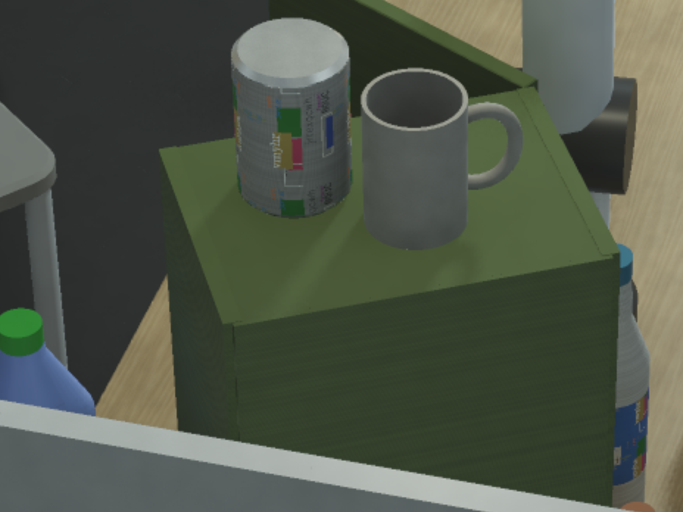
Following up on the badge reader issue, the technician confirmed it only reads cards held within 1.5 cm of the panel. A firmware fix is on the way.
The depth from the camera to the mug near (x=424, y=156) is 216 cm.
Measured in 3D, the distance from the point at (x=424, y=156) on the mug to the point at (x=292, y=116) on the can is 9 cm.
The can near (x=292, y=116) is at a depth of 218 cm.
